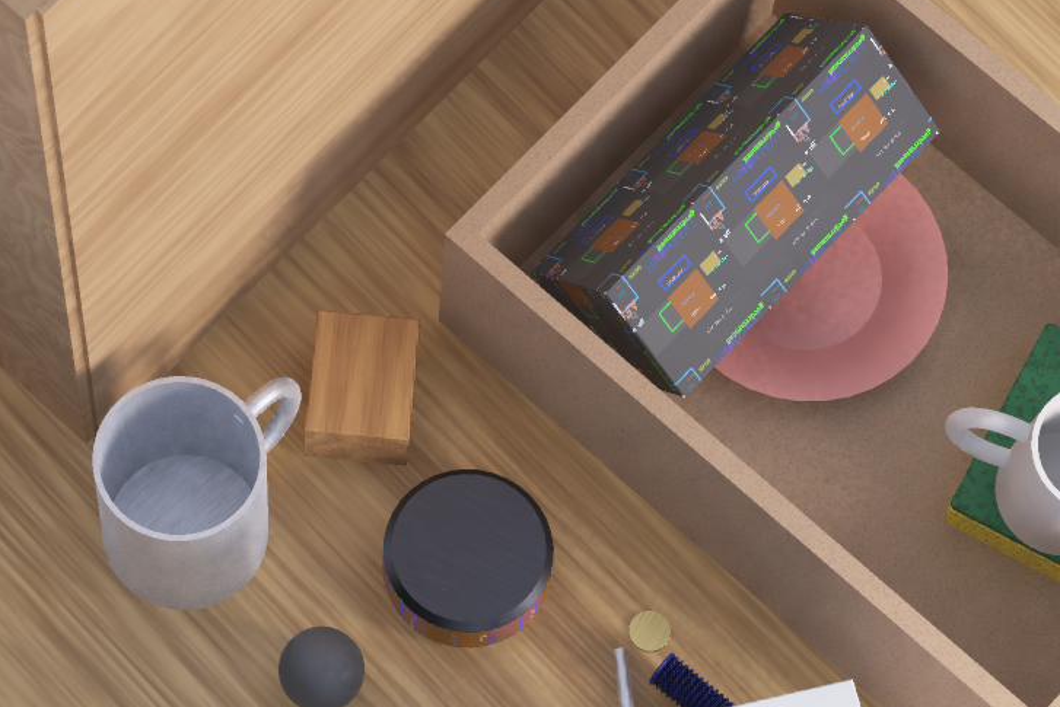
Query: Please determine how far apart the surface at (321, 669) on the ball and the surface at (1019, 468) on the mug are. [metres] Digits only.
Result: 0.35
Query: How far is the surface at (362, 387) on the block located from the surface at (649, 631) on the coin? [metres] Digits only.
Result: 0.19
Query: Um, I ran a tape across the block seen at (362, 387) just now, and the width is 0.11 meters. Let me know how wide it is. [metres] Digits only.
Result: 0.11
